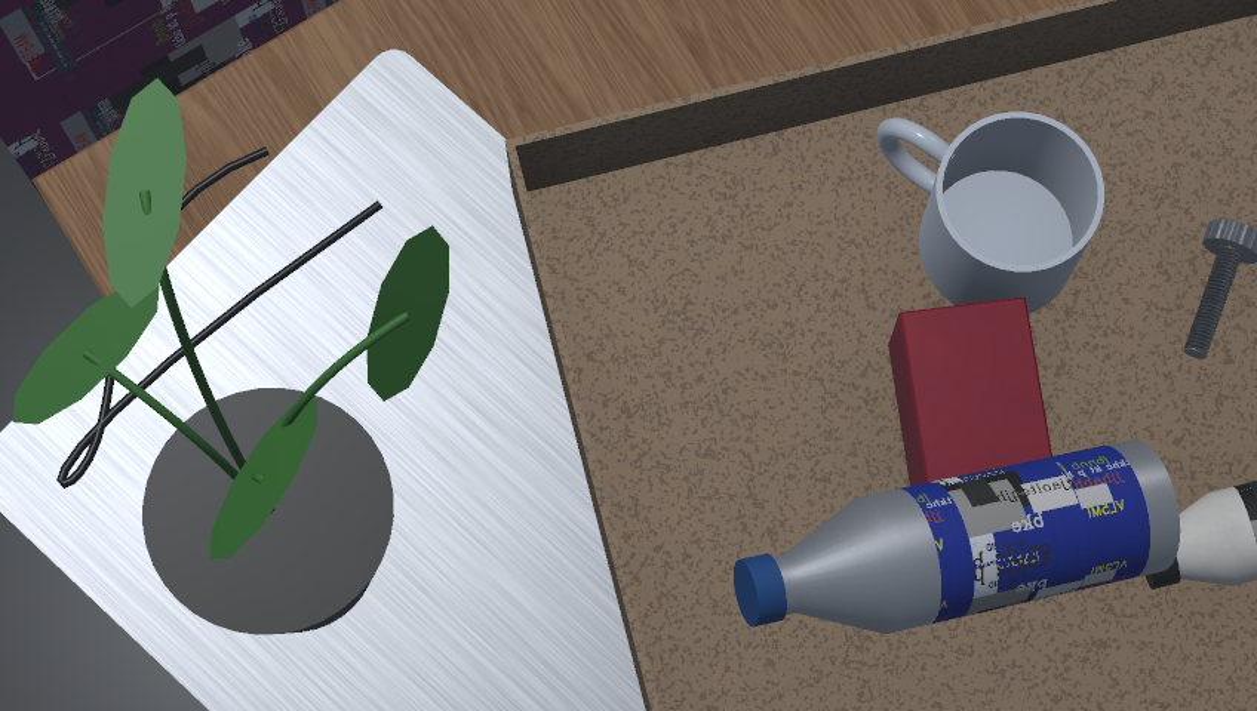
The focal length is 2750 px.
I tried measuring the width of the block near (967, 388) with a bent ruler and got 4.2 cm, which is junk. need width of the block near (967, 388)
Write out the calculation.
Distance from the camera ≈ 128.9 cm
Opposite edges: (897, 400), (1037, 377)
Span in the image = √((1037 − 897)² + (400 − 377)²) = 142 px
Real span = distance from the camera × span in the image ÷ focal length = 128.9 × 142 ÷ 2750 = 6.7 cm
